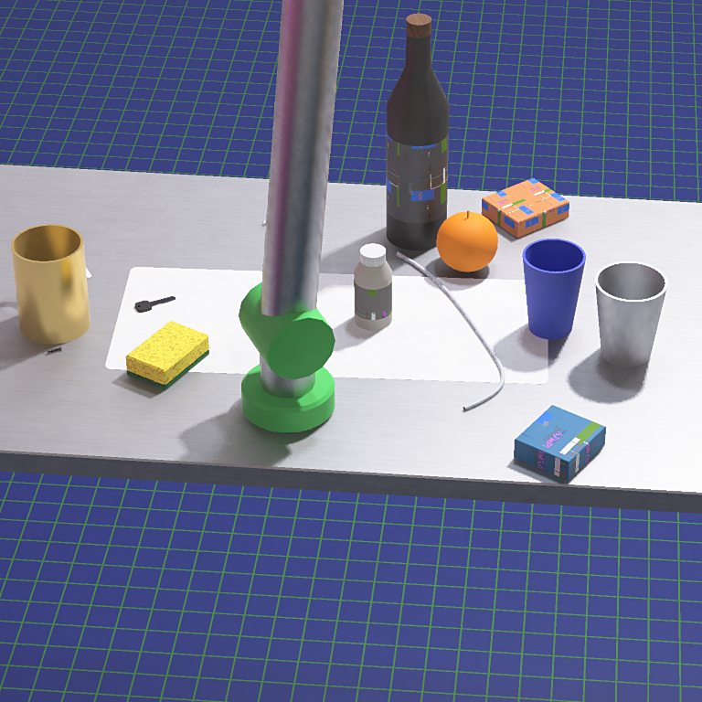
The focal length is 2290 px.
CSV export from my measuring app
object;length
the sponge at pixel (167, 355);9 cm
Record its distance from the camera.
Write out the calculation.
True size ~ 9.0 cm (as stated)
Edges: (138, 378), (198, 330)
Size in the image = sqrt((198 - 138)**2 + (378 - 330)**2) = 77 px
Distance from the camera = focal length * true size / size in the image = 2290 * 9.0 / 77 = 267.7 cm
